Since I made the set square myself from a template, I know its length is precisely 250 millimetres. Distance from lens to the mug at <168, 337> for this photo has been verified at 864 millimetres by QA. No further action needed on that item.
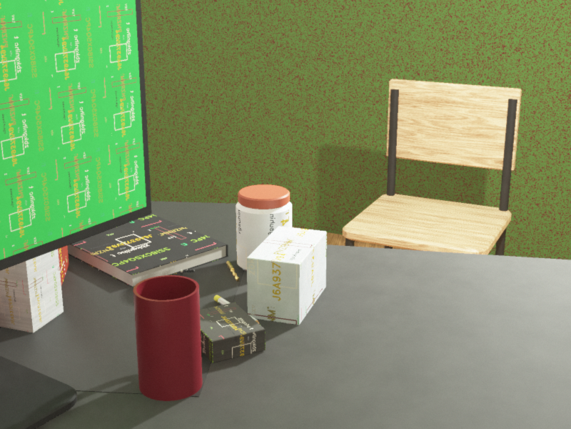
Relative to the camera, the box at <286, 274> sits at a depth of 1040 millimetres.
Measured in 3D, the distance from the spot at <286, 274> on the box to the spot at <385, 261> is 262 millimetres.
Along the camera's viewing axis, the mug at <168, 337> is 864 millimetres out.
